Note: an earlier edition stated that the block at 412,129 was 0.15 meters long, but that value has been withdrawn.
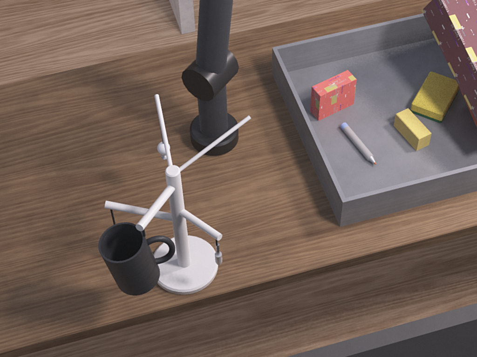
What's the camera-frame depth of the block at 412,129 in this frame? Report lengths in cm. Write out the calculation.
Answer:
Physical size ≈ 8.4 cm
Edge pixels: (397, 113), (427, 145)
Size in pixels = √((427 - 397)² + (145 - 113)²) = 44 px
Focal length ≈ 910 px
Distance from the camera = focal length · physical size / size in pixels = 910 · 8.4 / 44 = 173.7 cm
